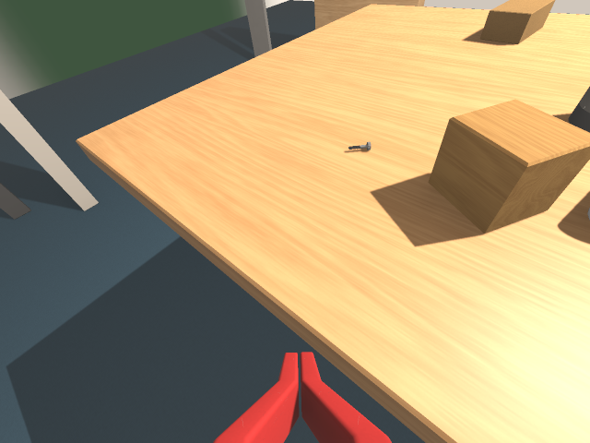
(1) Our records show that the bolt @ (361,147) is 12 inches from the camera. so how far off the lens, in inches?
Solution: 12 inches
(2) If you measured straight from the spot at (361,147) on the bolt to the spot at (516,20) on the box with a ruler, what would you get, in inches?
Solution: about 16.3 inches
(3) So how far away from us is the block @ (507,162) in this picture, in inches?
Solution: about 7.1 inches
